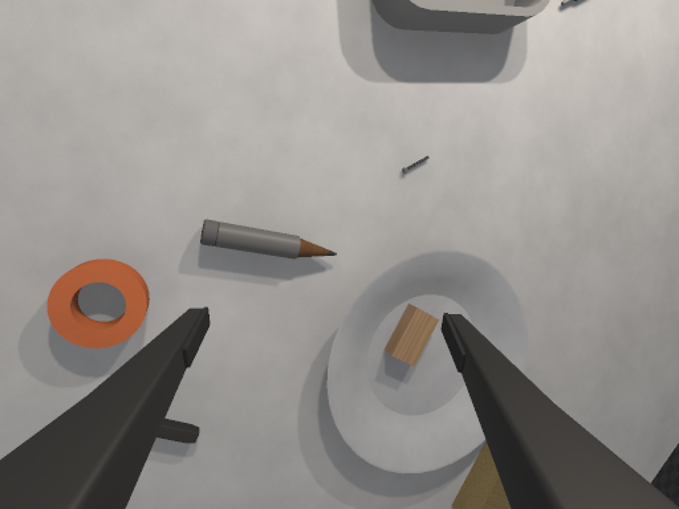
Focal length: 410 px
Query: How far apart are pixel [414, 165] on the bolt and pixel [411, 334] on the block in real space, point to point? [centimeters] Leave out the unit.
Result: 14.7
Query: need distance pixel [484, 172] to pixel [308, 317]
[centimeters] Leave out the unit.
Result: 21.1
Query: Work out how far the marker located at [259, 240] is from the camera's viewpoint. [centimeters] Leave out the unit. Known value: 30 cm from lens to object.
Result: 30
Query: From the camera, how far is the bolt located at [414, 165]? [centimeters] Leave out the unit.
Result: 35.3
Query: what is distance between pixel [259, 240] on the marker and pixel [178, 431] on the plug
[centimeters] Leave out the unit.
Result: 15.6
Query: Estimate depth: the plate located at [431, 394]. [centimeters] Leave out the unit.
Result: 39.1
